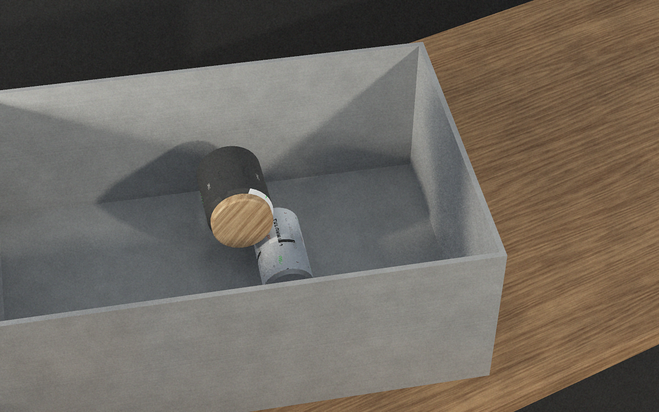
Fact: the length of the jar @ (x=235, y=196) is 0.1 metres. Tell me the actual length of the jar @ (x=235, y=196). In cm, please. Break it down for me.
Physical span = 10.0 cm, as given
No estimate is needed, so the answer is 10.0 cm.
